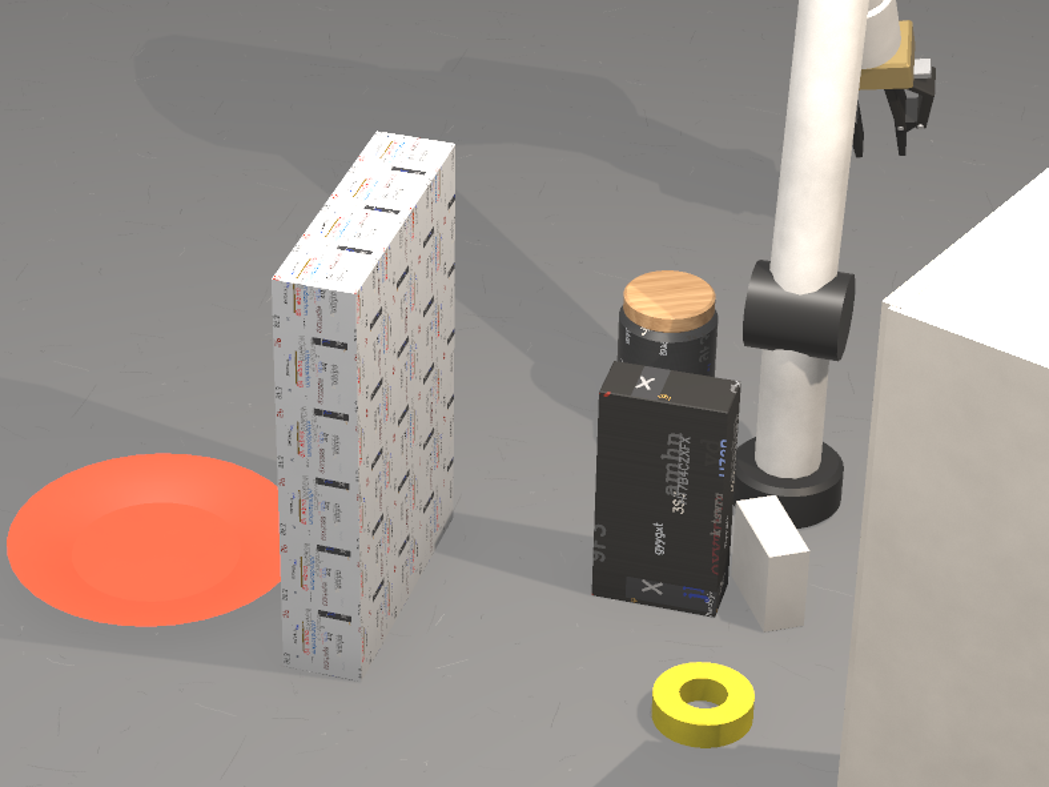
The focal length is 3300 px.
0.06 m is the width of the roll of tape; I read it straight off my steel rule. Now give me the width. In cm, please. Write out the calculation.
Physical span = 6.0 cm (your figure)
There's nothing to calculate: the width is 6.0 cm.
